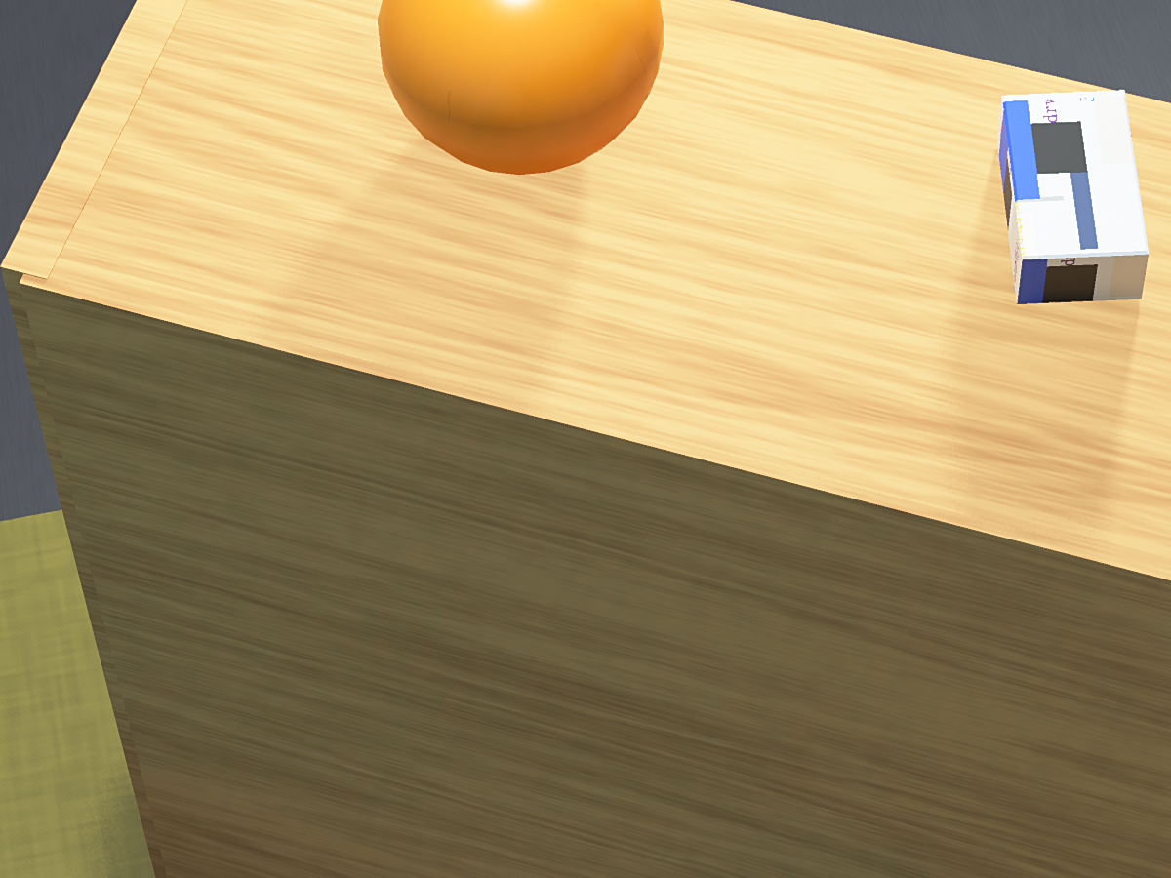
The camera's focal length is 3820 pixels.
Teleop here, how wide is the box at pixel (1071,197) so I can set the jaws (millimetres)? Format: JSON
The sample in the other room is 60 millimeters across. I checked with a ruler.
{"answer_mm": 39}

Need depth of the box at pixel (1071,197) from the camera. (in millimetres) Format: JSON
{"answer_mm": 1109}

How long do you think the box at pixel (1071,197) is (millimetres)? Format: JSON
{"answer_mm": 65}

